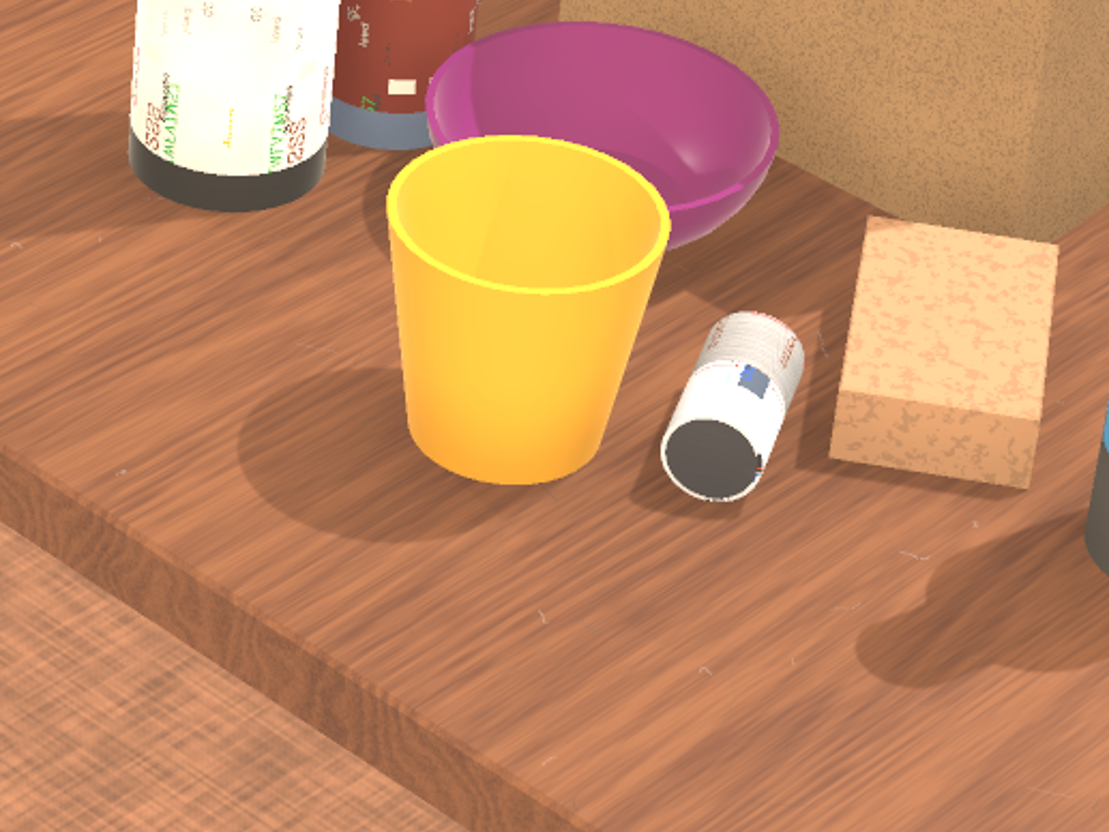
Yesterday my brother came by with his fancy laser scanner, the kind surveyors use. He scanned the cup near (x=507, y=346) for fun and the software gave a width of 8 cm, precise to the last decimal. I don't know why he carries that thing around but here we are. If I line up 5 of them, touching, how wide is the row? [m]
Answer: That would be 0.4 meters.
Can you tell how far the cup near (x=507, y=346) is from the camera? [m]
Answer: Depth: 1.57 meters.
